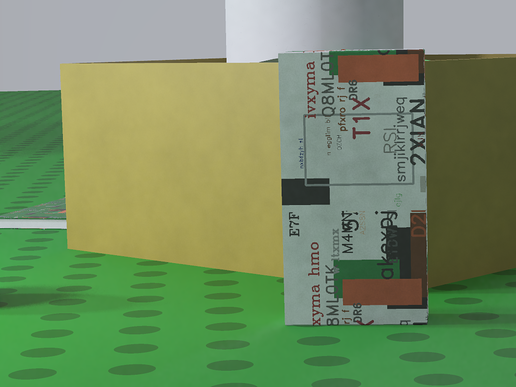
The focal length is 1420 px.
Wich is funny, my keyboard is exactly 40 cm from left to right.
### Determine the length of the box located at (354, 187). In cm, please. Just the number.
18

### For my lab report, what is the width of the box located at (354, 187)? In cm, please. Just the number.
9

